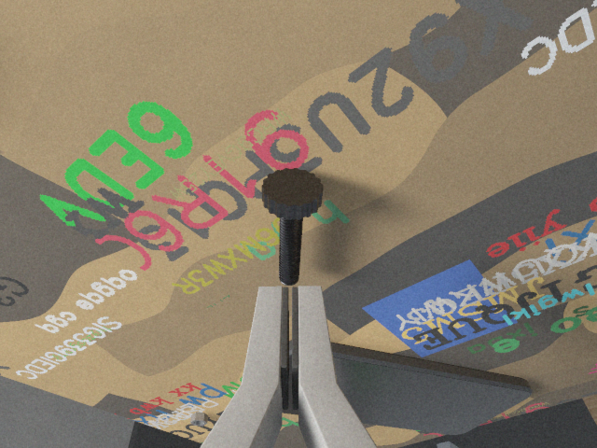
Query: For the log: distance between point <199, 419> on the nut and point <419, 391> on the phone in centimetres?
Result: 14
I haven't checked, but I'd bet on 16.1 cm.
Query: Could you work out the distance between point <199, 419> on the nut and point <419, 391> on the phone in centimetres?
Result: 14
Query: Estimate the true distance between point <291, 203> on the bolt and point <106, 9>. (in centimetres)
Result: 6.7
